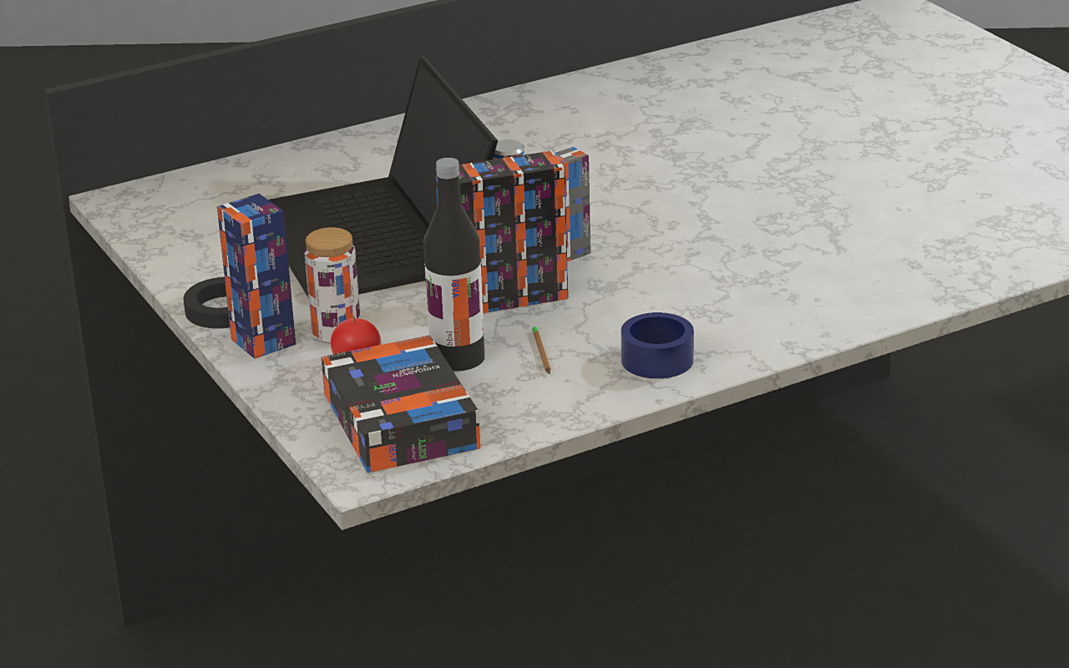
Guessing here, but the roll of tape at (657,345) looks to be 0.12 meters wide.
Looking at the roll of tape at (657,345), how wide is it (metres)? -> Approx. 0.1 meters
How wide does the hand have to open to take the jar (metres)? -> Approx. 0.07 meters
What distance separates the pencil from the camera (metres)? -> Approx. 3.24 meters
